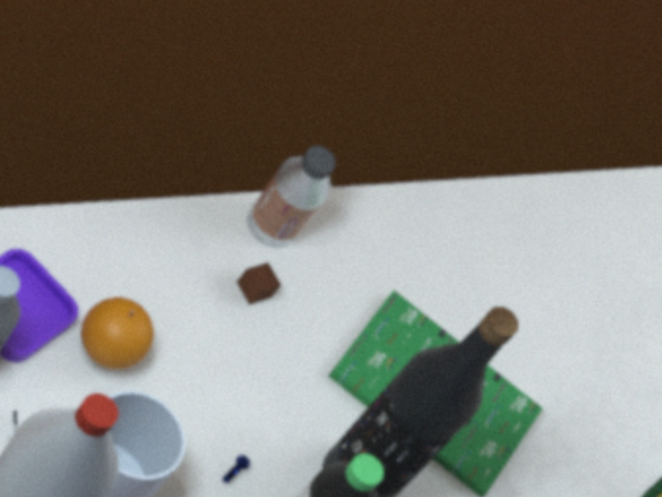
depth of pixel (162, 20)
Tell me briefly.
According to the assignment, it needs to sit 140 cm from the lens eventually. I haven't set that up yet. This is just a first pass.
Maybe 271 cm.

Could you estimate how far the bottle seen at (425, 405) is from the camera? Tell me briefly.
Looks like 230 cm.

